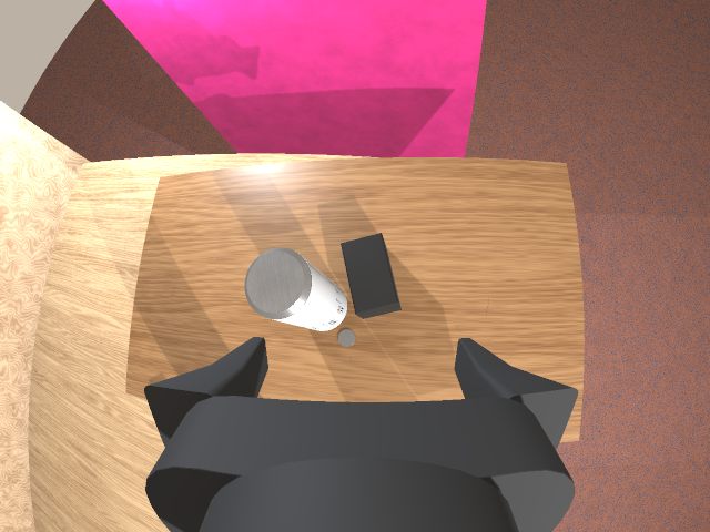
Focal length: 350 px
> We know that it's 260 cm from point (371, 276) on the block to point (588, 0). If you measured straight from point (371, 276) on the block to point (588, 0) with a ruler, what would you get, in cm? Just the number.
260
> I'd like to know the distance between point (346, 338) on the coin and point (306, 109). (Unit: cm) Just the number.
67.7
